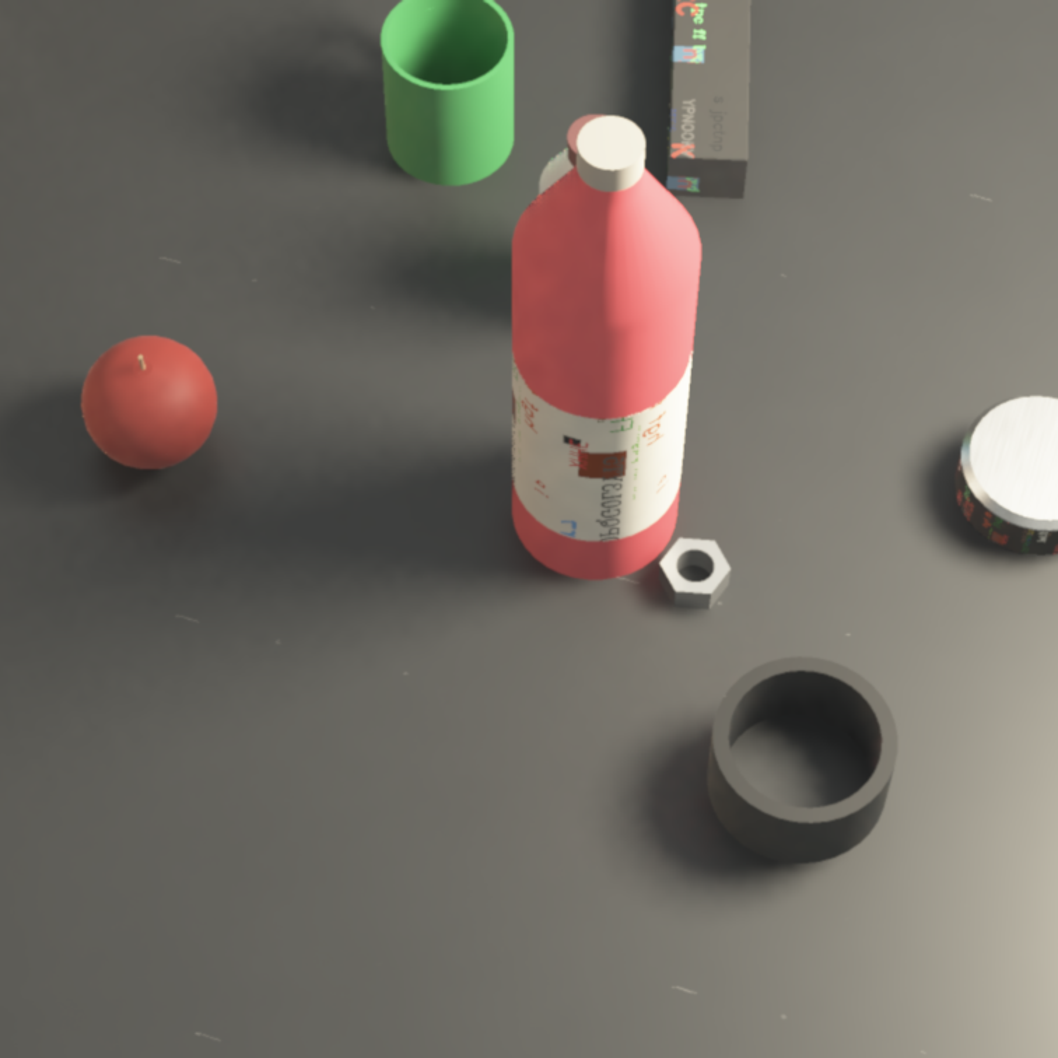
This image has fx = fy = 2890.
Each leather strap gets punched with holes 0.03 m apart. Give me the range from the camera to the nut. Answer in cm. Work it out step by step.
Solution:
True size: about 3.7 cm
Edges: (659, 573), (729, 573)
Size in the image = 729 - 659 = 70 px
Depth = focal length * true size / size in the image = 2890 * 3.7 / 70 = 152.8 cm
